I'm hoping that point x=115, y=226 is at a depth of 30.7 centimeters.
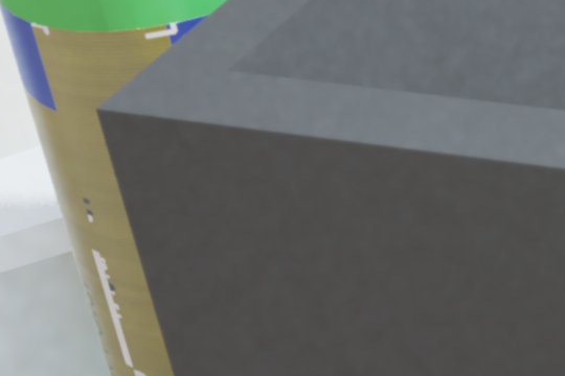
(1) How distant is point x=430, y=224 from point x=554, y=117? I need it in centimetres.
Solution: 1.9
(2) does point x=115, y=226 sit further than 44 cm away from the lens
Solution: Yes.
